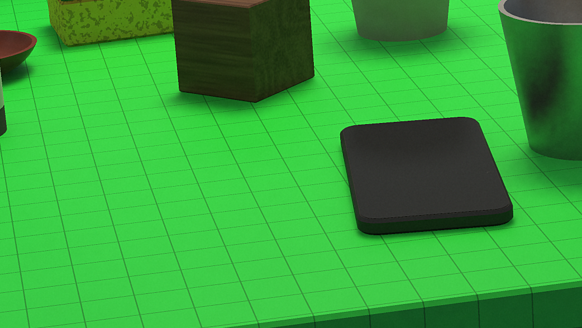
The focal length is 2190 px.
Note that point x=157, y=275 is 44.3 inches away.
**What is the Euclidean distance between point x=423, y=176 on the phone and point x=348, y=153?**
2.6 inches.

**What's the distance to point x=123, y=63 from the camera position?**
59.9 inches.

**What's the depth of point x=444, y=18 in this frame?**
60.5 inches.

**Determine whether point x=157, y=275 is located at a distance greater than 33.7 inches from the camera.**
Yep.

